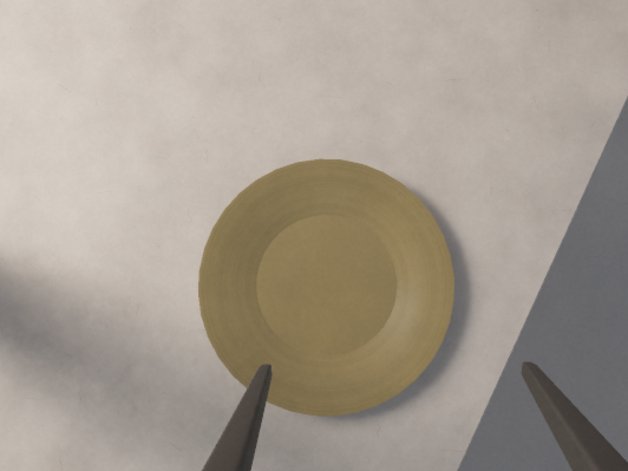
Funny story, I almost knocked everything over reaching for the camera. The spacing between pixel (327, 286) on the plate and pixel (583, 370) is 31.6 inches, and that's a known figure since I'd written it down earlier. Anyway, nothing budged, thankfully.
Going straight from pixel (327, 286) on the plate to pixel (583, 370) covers 31.6 inches.
